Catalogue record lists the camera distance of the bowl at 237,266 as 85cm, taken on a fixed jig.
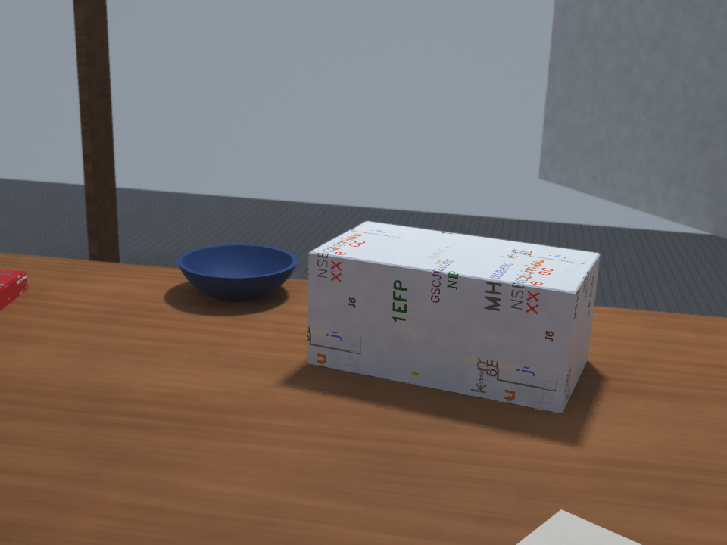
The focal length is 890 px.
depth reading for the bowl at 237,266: 85cm
